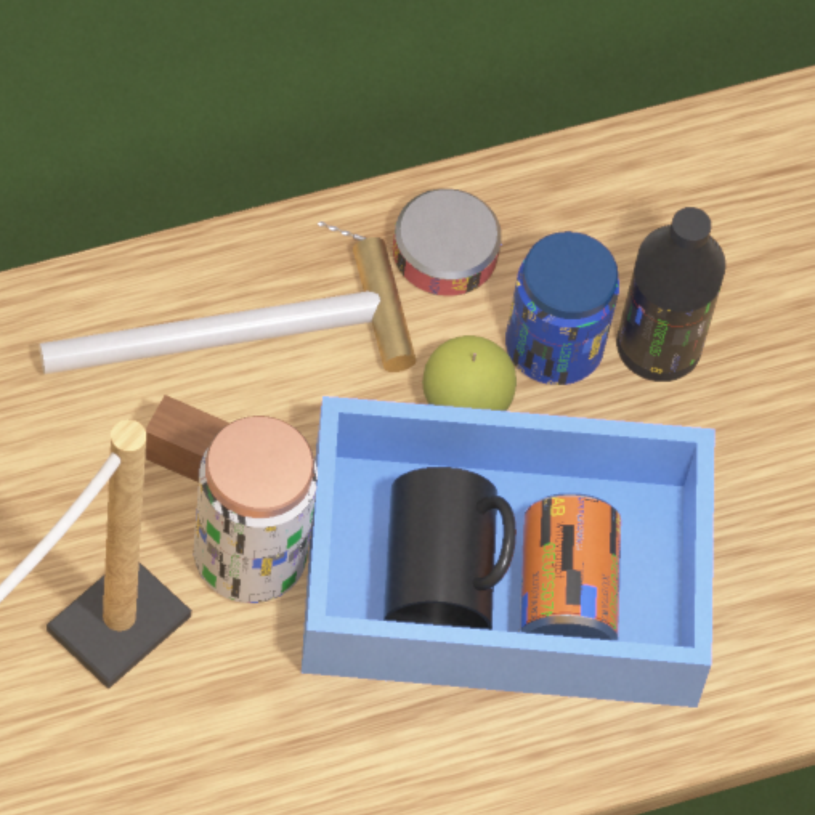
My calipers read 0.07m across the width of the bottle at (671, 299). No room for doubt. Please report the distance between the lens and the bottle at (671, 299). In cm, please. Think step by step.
Physical size = 7.0 cm, as given
Endpoints: (630, 282), (714, 305)
Apparent size = sqrt((714 - 630)^2 + (305 - 282)^2) = 87 px
Focal length: about 4160 px
Depth = focal length * physical size / apparent size = 4160 * 7.0 / 87 = 334.7 cm
